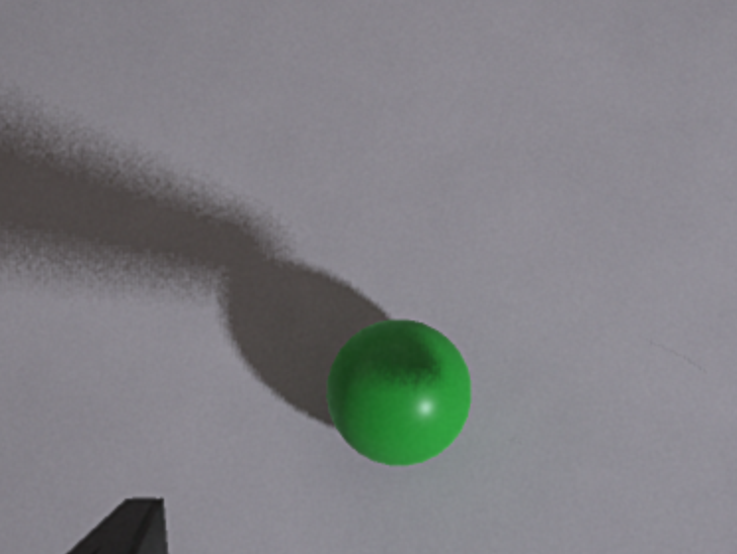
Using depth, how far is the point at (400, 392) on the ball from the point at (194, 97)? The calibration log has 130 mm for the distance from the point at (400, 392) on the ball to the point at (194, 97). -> 130 mm.
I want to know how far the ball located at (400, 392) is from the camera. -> 216 mm.
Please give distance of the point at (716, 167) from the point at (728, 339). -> 53 mm.
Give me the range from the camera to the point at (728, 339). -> 252 mm.
